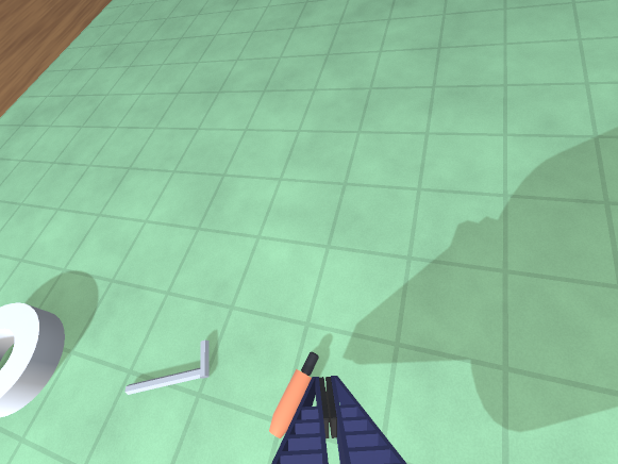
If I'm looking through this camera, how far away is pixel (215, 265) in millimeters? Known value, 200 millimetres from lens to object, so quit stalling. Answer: 200 millimetres
